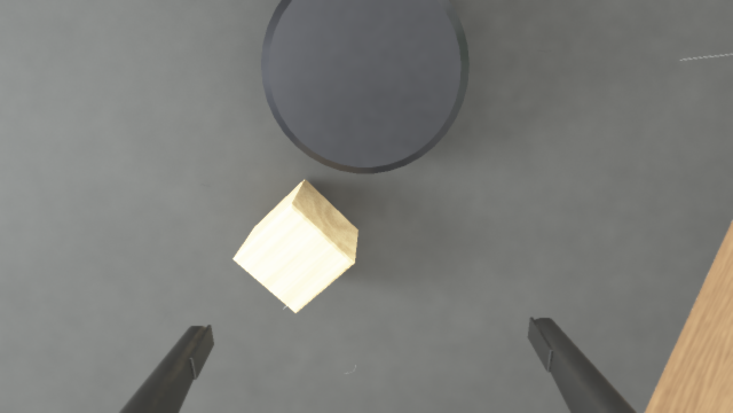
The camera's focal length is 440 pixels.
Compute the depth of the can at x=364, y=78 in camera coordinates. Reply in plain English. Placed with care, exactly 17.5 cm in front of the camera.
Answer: In camera coordinates, the can at x=364, y=78 has a depth of 17.5 cm.
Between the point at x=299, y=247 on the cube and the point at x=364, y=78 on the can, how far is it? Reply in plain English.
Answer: The segment joining the point at x=364, y=78 on the can and the point at x=299, y=247 on the cube has a length of 7.8 cm.
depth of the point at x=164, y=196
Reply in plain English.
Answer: Seen from the camera, the point at x=164, y=196 lies at a depth of 23.2 cm.
